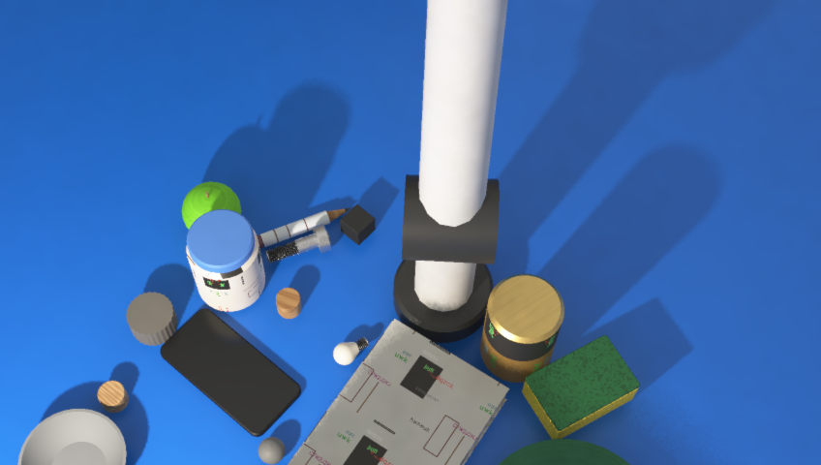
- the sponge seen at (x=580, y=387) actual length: 103 mm
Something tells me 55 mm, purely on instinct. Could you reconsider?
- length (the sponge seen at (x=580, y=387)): 103 mm
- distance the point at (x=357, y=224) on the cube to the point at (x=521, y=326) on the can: 239 mm
